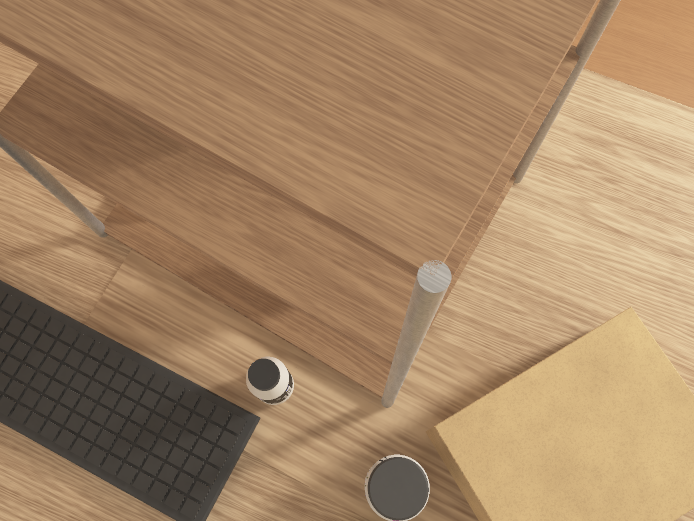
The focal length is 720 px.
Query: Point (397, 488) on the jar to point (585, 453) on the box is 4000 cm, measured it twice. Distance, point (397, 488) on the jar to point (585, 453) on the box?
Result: About 17.8 cm, going by the photo. Is 4000 cm a typo?
